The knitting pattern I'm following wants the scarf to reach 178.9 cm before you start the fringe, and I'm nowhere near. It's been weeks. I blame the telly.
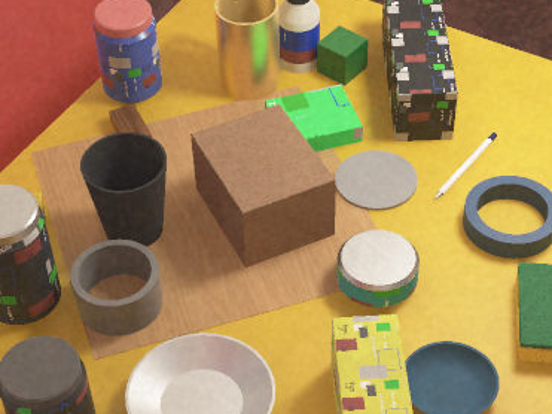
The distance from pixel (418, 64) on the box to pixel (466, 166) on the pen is 13 cm.
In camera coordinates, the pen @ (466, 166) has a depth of 141.5 cm.
